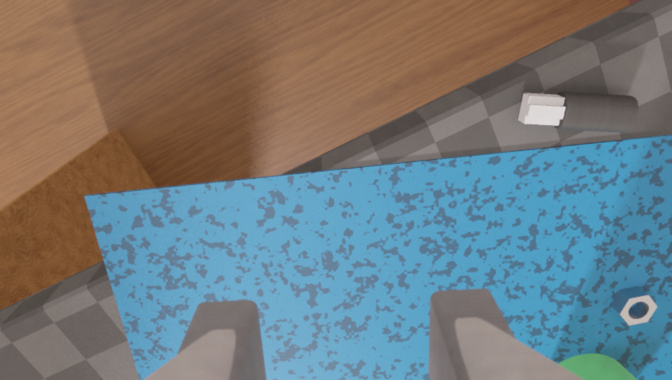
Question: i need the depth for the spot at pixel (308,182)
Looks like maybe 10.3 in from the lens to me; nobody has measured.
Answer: 8.8 in

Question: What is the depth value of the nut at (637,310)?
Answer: 10 in

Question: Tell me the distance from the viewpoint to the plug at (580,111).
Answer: 8 in

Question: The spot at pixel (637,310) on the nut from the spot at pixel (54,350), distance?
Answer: 11.5 in

